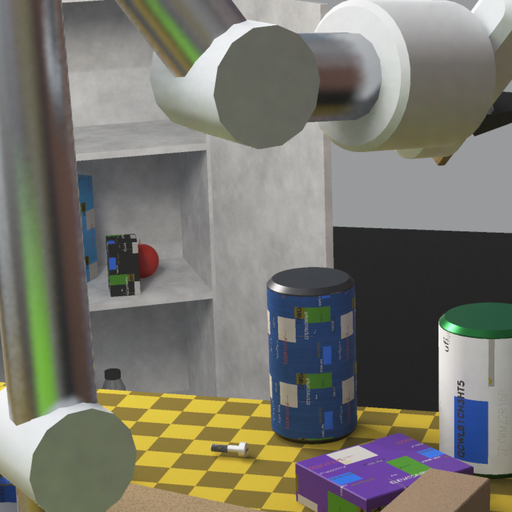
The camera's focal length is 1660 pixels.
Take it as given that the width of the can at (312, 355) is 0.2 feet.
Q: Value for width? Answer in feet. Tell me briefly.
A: 0.2 feet wide.
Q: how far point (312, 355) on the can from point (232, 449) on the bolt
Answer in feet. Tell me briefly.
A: Straight line: 0.3 feet.
